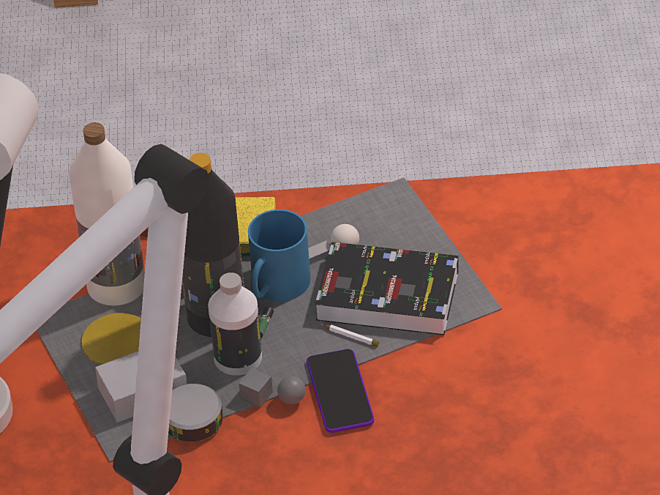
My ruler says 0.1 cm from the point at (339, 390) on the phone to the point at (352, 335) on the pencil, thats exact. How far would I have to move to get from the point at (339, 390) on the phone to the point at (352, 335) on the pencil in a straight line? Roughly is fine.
I think there's been a mix-up: it looks like 0.1 meters, not 0.1 cm.
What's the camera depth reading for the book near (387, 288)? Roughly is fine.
about 3.7 meters
